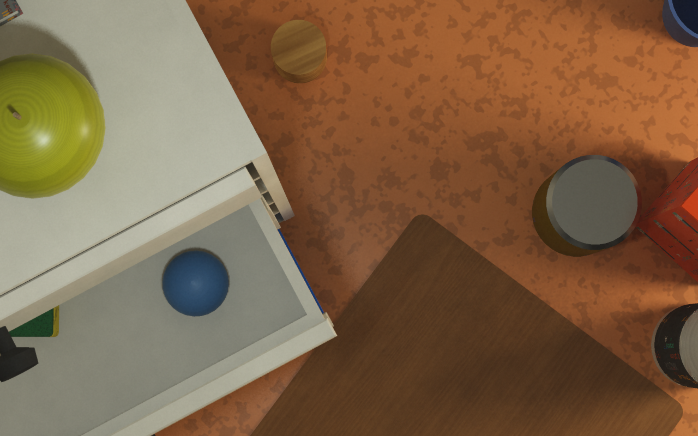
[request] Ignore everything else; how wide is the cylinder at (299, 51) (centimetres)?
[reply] 4.4 cm, roughly.
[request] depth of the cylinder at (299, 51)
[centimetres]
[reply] Depth: 135.6 cm.
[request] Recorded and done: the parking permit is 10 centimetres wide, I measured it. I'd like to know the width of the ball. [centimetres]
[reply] I'd say 4.2 cm.
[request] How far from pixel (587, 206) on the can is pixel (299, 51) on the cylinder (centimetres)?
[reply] Close to 26.7 cm.
